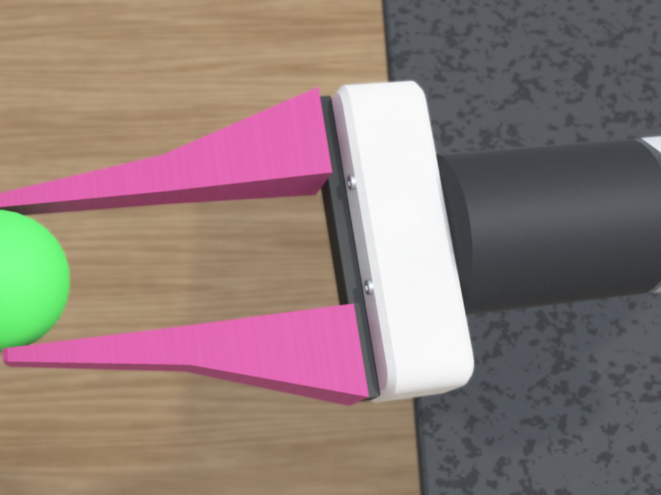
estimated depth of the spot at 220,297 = 139.8 centimeters
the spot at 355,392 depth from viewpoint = 33.3 centimeters
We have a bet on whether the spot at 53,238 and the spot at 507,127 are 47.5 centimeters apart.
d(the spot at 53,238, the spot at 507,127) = 45.8 centimeters
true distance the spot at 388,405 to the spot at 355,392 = 98.4 centimeters
